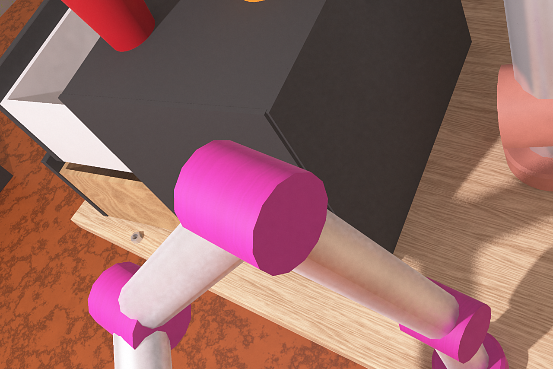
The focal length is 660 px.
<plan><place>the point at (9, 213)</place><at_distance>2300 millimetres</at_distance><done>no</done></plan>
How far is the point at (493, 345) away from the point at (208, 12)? About 466 millimetres.
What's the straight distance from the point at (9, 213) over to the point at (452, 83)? About 2108 millimetres.
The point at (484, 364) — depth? About 680 millimetres.
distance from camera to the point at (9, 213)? About 2593 millimetres.
